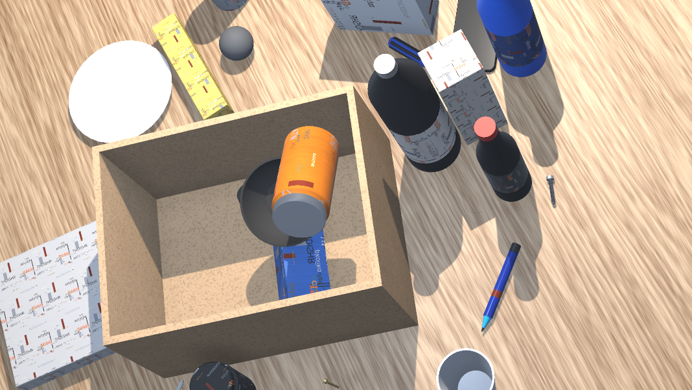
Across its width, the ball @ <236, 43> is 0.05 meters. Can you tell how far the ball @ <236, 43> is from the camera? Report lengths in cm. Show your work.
Real size = 5.0 cm, as given
Edges: (224, 55), (248, 31)
Size in pixels = √((248 - 224)² + (55 - 31)²) = 34 px
Focal length ≈ 1400 px
Distance from the camera = focal length × real size / size in pixels = 1400 × 5.0 / 34 = 205.9 cm
